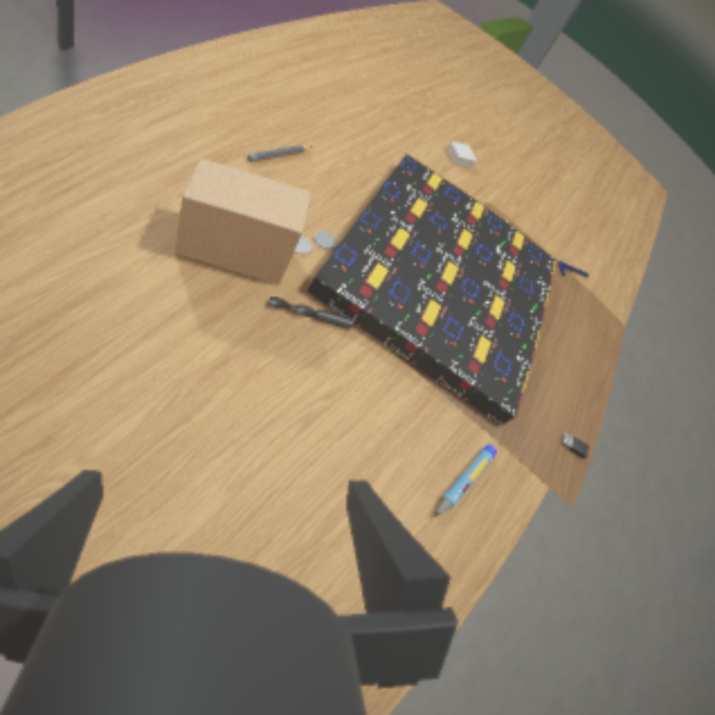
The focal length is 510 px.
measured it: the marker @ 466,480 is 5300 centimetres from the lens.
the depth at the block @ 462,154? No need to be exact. approx. 66 centimetres
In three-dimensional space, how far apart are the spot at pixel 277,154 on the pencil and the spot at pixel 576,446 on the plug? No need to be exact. approx. 46 centimetres
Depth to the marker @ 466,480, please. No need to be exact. Roughly 44 centimetres. The 5300 centimetres figure must have the wrong number or unit.
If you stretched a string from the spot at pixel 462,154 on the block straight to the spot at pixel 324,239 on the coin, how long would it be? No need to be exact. approx. 29 centimetres
